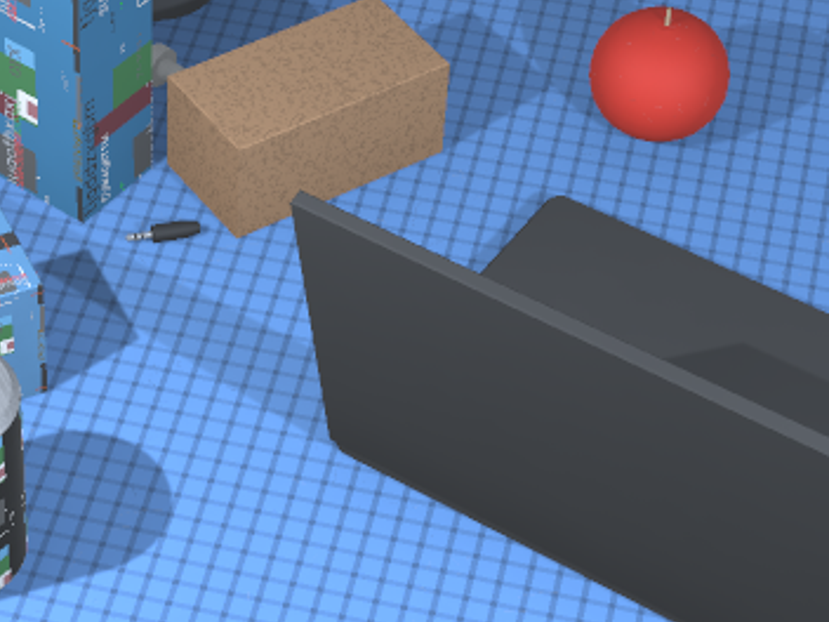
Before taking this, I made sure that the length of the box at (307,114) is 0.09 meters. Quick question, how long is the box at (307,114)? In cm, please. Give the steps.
Physical size = 9.0 cm (given)
No estimate is needed, so the answer is 9.0 cm.
